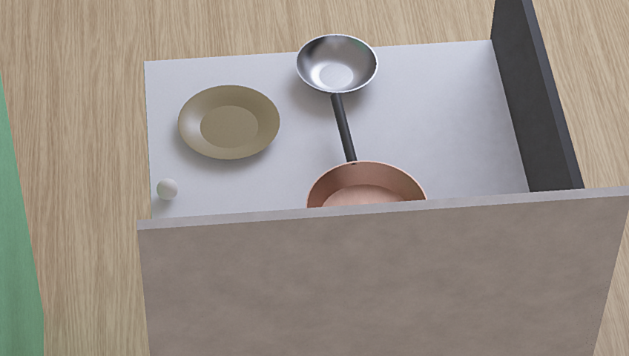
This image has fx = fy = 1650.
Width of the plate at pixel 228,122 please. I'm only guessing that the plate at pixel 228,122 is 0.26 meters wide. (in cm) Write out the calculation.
Distance ~ 338.4 cm
Opposite edges: (177, 122), (280, 122)
Apparent size = 280 - 177 = 103 px
Physical size = distance * apparent size / focal length = 338.4 * 103 / 1650 = 21.1 cm
